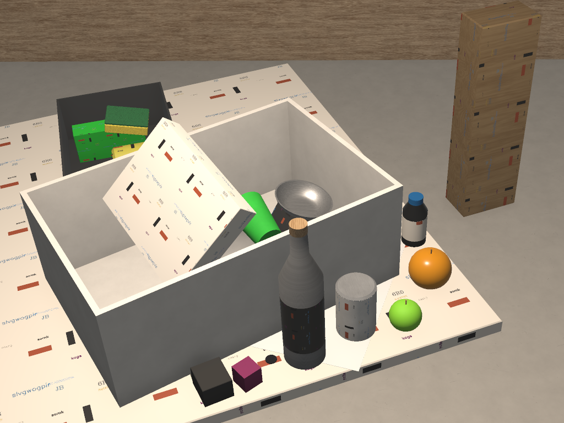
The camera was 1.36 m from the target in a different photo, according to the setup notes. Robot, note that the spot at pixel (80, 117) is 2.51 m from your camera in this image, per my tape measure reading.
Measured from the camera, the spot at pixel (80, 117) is 2.51 m away.
